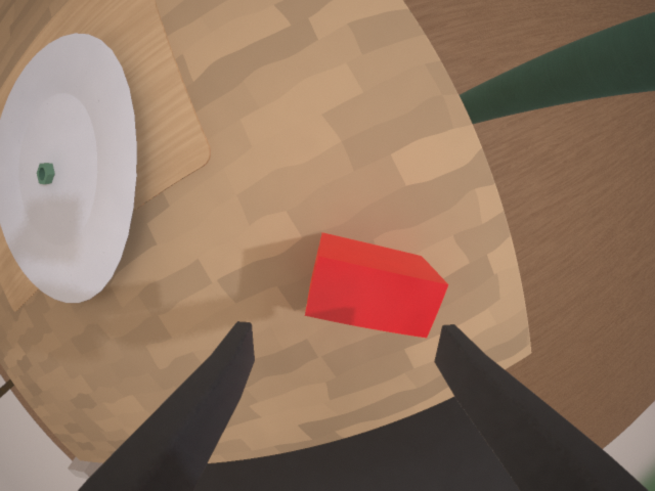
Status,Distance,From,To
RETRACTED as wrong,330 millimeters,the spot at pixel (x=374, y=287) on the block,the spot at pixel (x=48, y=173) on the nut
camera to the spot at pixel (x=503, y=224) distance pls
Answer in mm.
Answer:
161
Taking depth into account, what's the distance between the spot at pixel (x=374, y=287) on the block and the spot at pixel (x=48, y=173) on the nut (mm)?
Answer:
243
